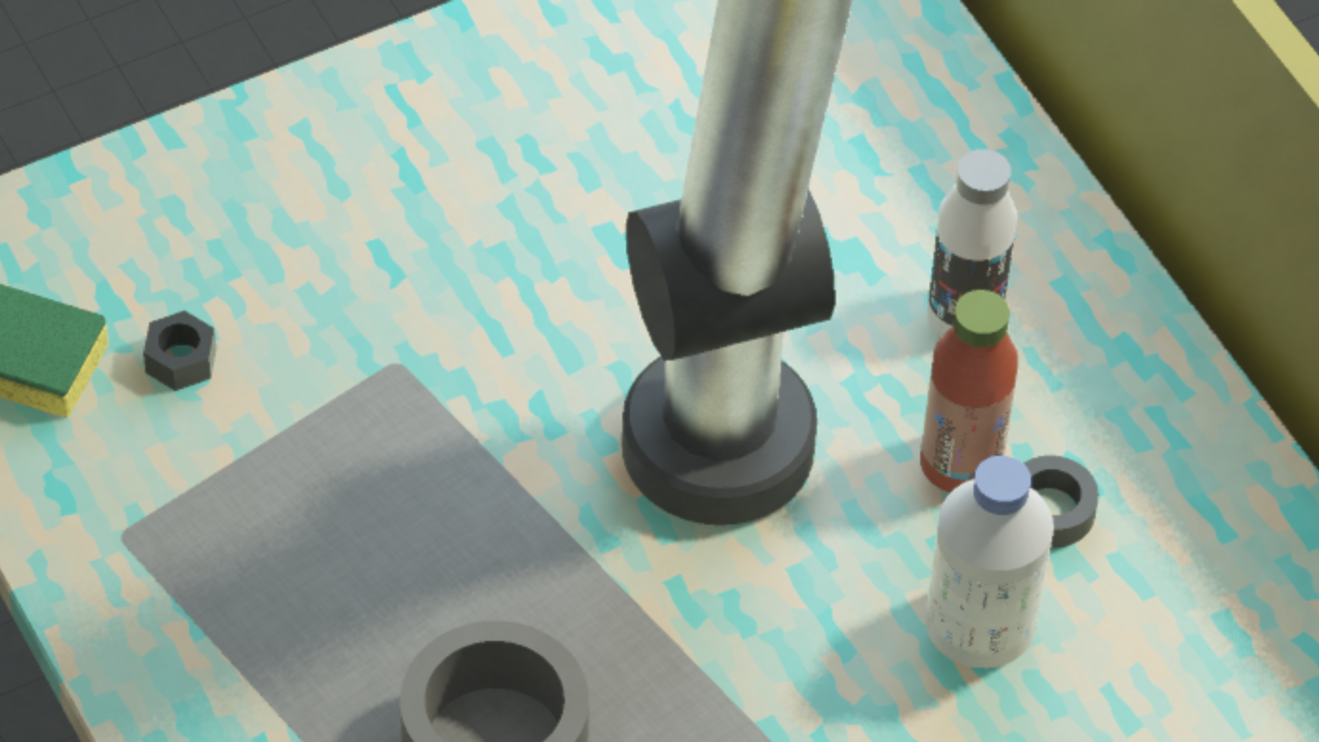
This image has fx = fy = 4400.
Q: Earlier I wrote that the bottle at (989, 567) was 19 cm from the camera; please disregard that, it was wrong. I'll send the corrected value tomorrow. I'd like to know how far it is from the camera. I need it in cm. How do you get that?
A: True span ≈ 6.1 cm
Edge pixels: (933, 553), (1045, 569)
Span in pixels = √((1045 - 933)² + (569 - 553)²) = 113 px
Distance from the camera = focal length · true span / span in pixels = 4400 · 6.1 / 113 = 237.5 cm
